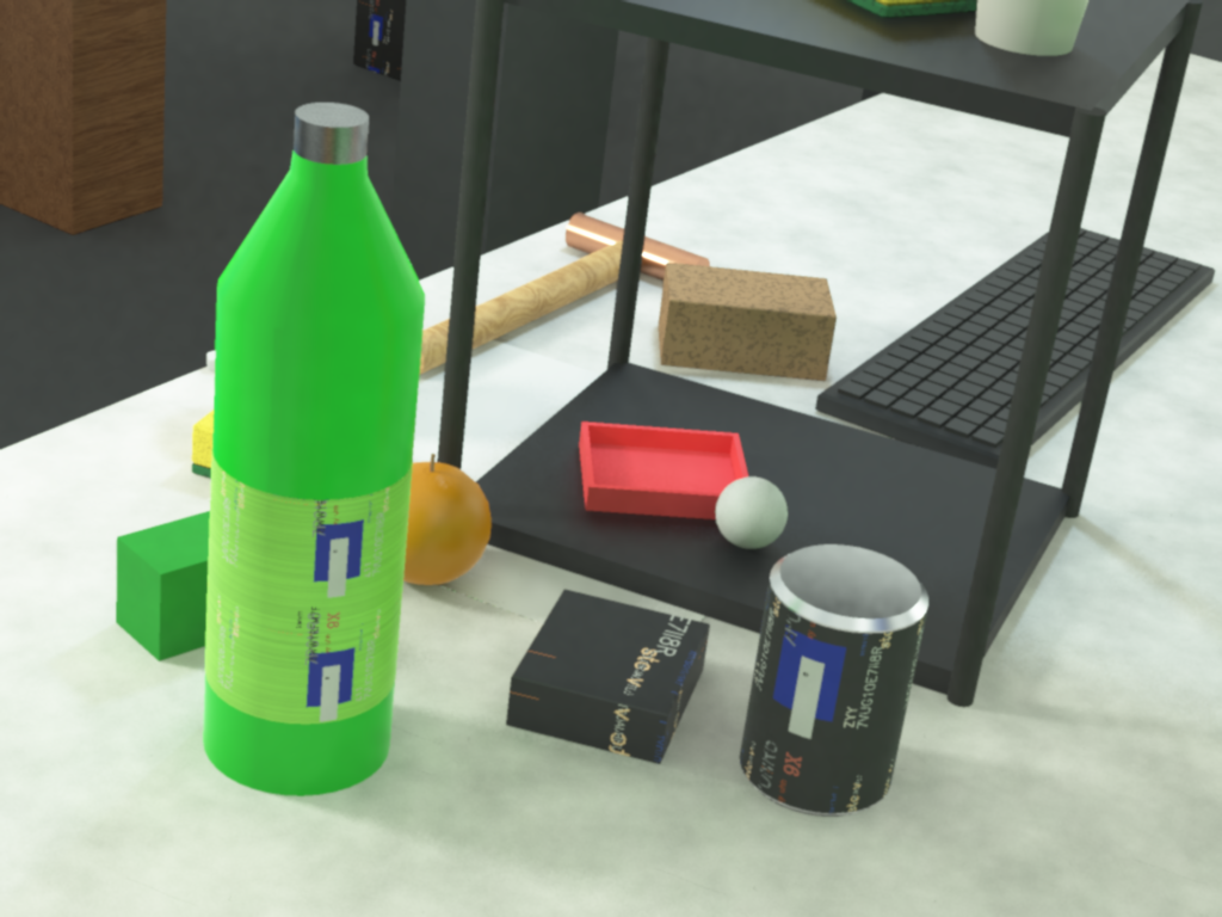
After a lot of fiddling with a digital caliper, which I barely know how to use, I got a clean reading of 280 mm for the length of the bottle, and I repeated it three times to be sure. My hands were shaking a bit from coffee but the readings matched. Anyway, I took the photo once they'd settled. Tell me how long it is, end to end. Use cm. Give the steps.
Real size: about 28.0 cm (your figure)
So the length is 28.0 cm.
